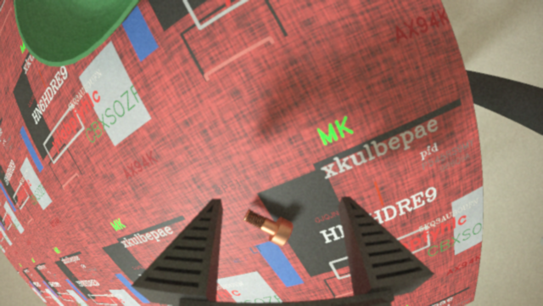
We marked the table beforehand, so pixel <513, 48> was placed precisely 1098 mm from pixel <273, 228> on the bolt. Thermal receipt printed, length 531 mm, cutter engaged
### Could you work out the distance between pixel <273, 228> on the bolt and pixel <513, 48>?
1098 mm

